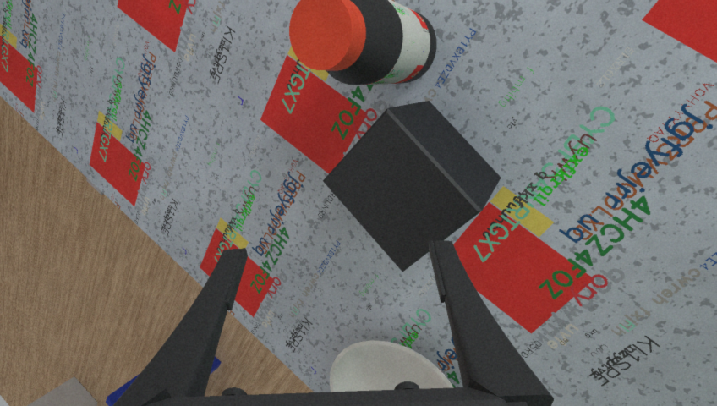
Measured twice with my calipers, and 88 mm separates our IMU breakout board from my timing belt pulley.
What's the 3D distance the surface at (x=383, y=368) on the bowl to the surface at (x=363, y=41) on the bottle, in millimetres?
Straight line: 258 mm.
